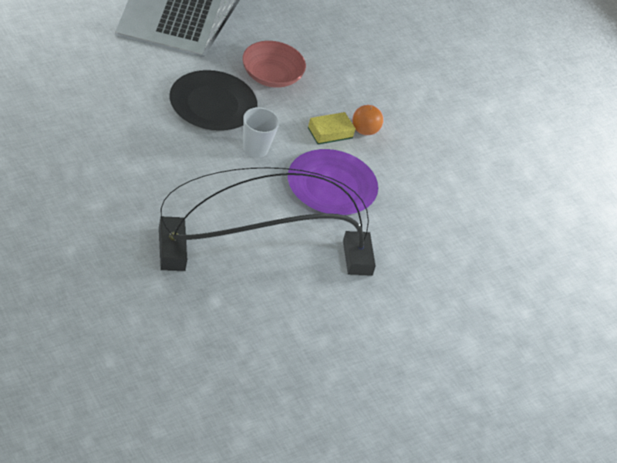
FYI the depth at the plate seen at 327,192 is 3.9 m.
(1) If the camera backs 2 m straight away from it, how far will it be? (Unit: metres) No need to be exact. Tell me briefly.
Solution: Going by the figure you gave, it's 5.9 m.
